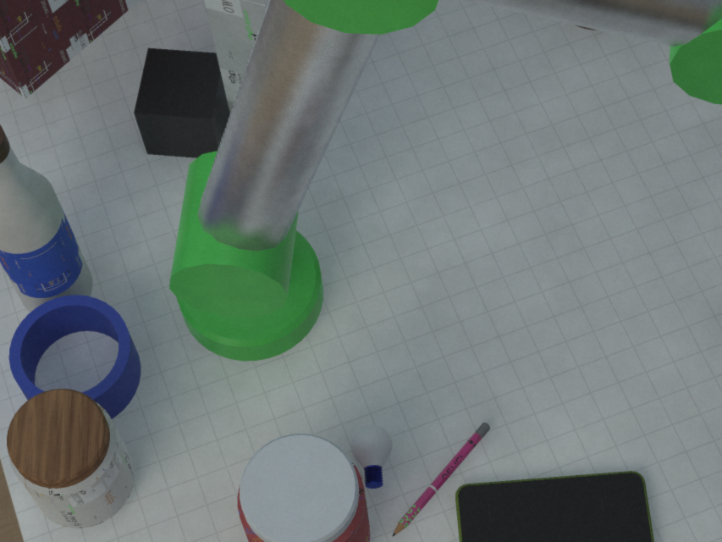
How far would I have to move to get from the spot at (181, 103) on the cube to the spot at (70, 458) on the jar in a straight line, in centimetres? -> approximately 32.6 cm
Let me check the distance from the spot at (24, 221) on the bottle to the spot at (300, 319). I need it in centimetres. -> approximately 22.7 cm
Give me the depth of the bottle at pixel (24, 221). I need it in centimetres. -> approximately 116.1 cm
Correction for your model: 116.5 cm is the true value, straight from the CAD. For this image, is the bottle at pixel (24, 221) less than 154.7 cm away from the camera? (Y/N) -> Y
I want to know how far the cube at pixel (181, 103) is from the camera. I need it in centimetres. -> approximately 130.8 cm
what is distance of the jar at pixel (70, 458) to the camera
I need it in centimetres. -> approximately 113.3 cm
